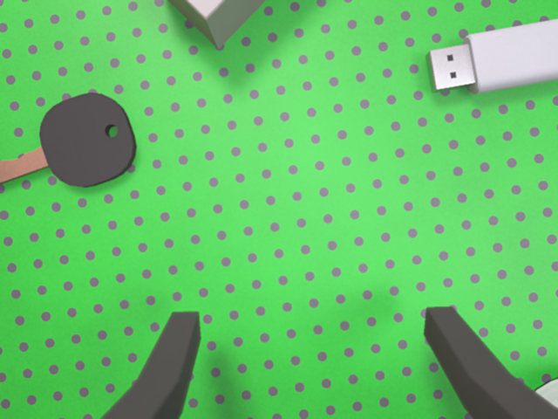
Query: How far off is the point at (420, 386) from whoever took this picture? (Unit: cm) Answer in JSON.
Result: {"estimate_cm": 13.7}
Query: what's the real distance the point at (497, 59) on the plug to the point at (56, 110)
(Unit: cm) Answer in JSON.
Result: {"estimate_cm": 13.5}
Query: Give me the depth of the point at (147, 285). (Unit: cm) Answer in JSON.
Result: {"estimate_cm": 13.9}
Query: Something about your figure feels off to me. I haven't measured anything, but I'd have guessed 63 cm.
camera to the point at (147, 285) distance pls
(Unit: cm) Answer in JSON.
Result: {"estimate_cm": 13.9}
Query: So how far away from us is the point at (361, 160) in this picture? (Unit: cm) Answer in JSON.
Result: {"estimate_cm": 13.8}
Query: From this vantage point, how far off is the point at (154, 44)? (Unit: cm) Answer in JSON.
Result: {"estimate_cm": 13.9}
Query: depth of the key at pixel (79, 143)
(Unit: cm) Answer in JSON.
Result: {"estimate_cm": 13.6}
